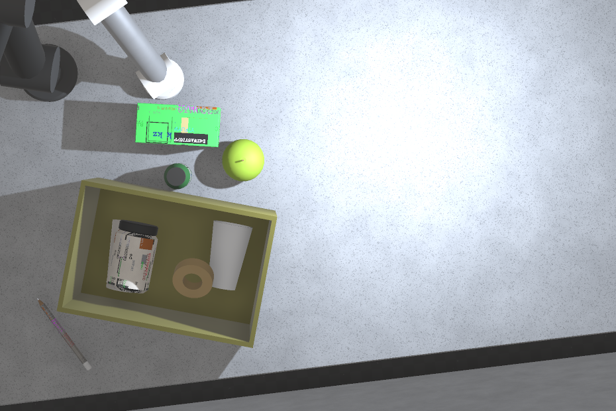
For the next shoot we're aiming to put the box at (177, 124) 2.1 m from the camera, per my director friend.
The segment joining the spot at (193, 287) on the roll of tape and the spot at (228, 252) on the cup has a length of 0.08 m.
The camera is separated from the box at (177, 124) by 2.2 m.
